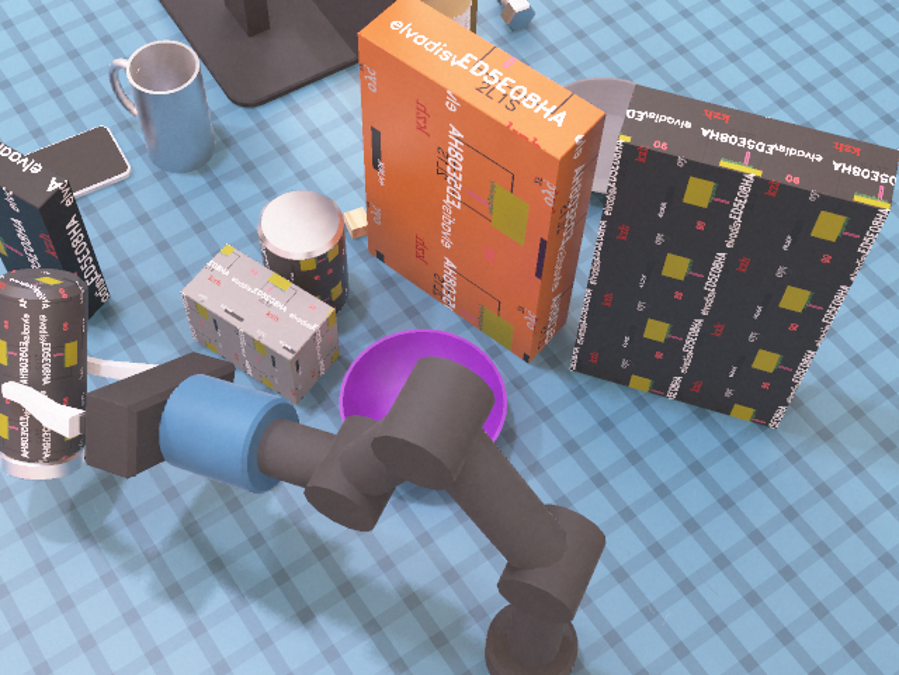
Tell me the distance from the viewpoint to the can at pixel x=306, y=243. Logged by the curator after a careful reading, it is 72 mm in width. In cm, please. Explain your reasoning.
Real size = 7.2 cm (given)
Edge pixels: (262, 255), (346, 249)
Apparent size = sqrt((346 - 262)^2 + (255 - 249)^2) = 84 px
Focal length: about 1280 px
Depth = focal length * real size / apparent size = 1280 * 7.2 / 84 = 109.7 cm
